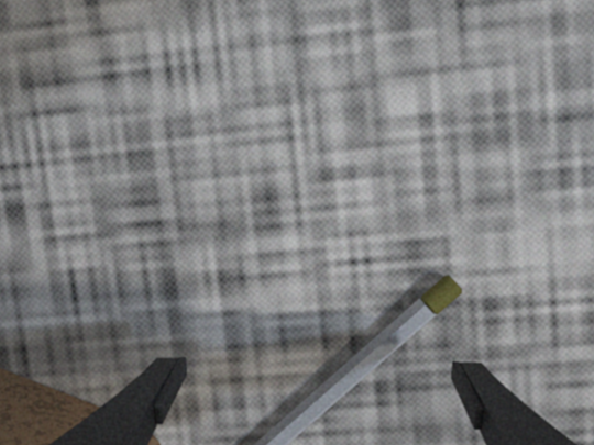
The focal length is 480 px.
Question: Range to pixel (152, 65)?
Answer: Roughly 17.2 centimetres

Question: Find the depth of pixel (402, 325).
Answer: Roughly 16.4 centimetres

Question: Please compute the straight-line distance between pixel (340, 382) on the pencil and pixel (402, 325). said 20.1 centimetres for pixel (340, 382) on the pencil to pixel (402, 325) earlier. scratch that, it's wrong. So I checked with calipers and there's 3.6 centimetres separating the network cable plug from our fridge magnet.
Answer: Roughly 3 centimetres

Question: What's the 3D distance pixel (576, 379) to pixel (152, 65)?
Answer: Roughly 18.7 centimetres

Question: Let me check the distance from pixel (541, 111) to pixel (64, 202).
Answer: Roughly 17.2 centimetres

